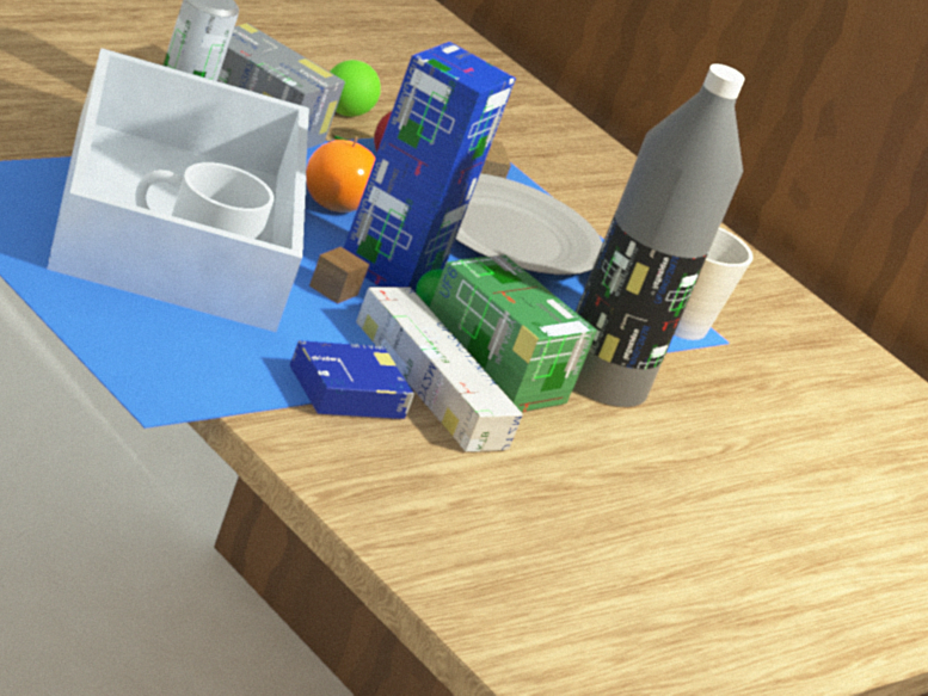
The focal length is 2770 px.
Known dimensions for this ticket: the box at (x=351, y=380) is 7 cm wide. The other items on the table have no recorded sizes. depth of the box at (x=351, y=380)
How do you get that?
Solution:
True span: about 7.0 cm (your figure)
Edges: (297, 376), (406, 384)
Apparent span = sqrt((406 - 297)^2 + (384 - 376)^2) = 109 px
Depth = focal length * true span / apparent span = 2770 * 7.0 / 109 = 177.9 cm
